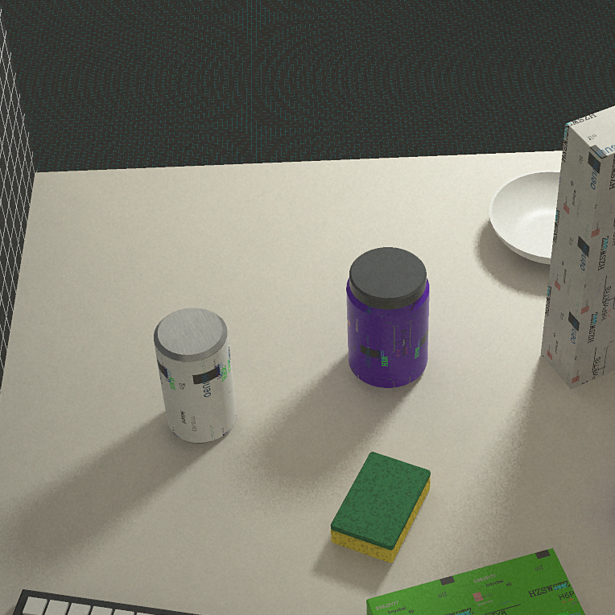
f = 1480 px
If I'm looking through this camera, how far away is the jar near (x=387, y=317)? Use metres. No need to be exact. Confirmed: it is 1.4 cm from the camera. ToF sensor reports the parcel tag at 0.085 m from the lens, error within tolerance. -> 1.4 cm can't be right. It looks like about 1.4 m.
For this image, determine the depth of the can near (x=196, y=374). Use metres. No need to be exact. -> Roughly 1.3 m from the viewpoint.
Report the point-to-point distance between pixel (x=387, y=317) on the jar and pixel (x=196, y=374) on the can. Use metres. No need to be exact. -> approx 0.2 m
